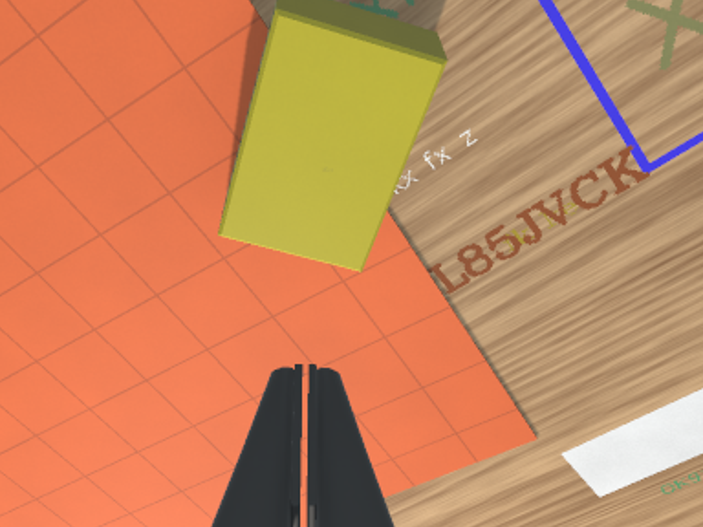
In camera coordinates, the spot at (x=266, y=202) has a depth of 16.8cm.
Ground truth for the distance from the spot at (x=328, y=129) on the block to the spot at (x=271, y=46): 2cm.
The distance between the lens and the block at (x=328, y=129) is 15.7cm.
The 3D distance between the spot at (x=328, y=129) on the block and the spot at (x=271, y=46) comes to 2cm.
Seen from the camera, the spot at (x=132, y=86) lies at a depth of 17cm.
